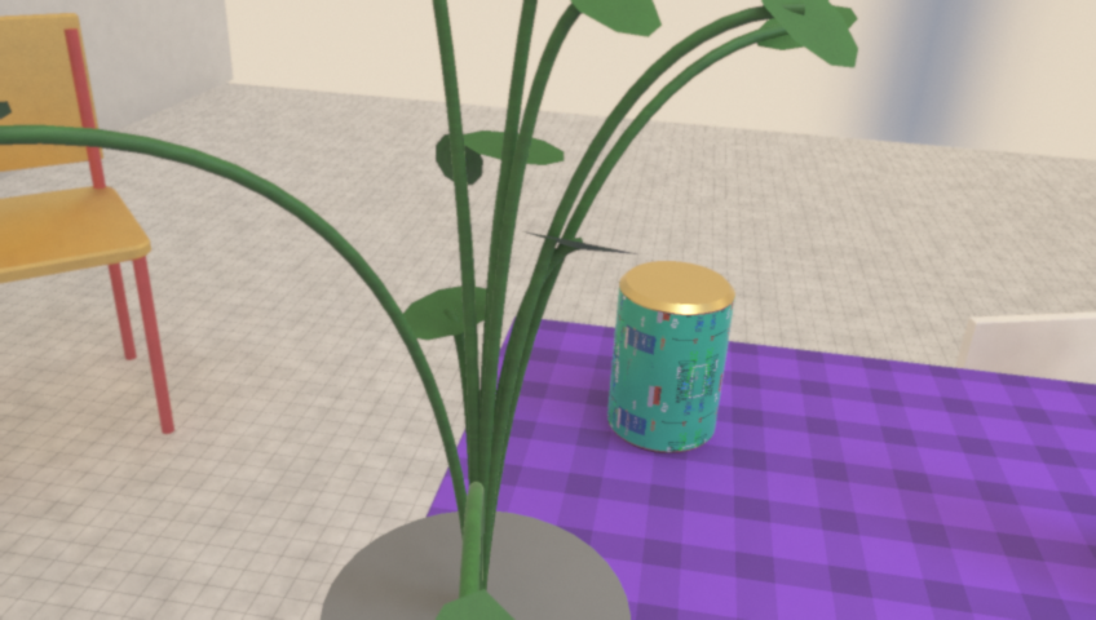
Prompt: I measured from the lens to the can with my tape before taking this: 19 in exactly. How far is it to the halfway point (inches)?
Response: 9.5 in

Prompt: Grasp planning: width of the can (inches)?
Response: 2.4 in

